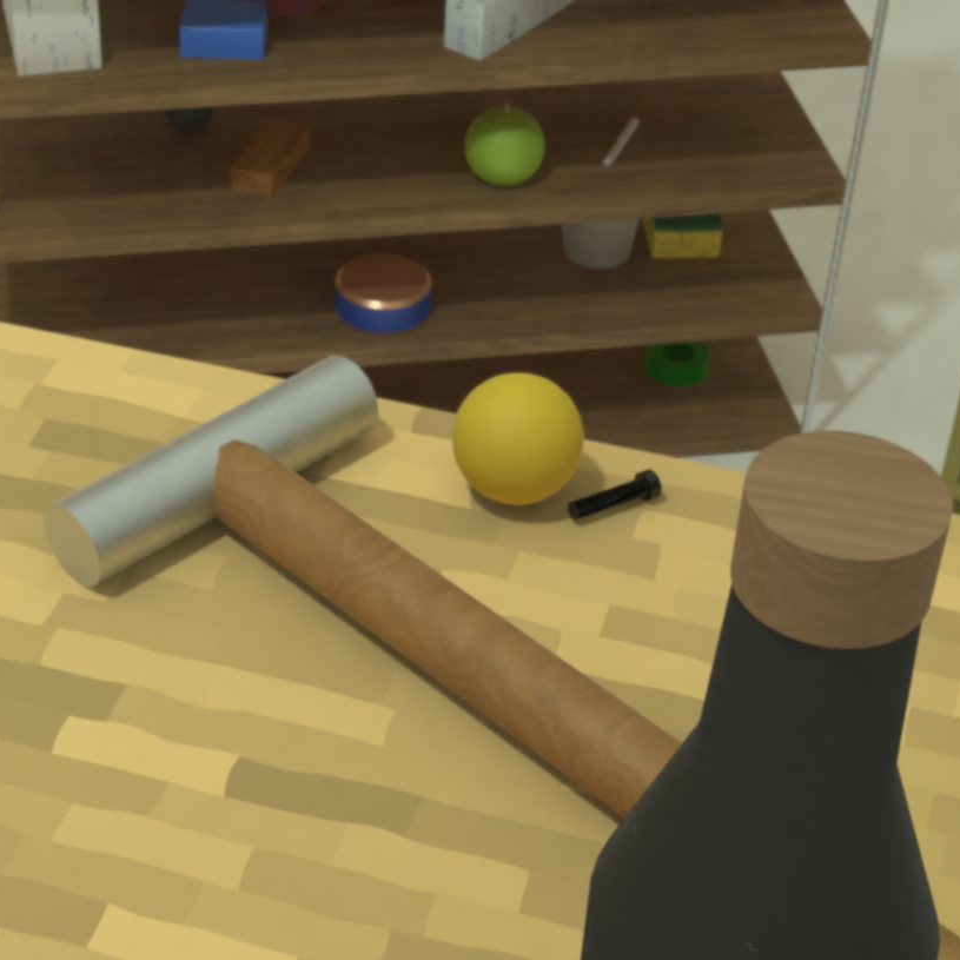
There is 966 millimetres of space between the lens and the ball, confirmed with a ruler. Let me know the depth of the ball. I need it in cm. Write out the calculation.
Depth ≈ 96.6 cm (from the question)
There's nothing to calculate: the depth is 96.6 cm.
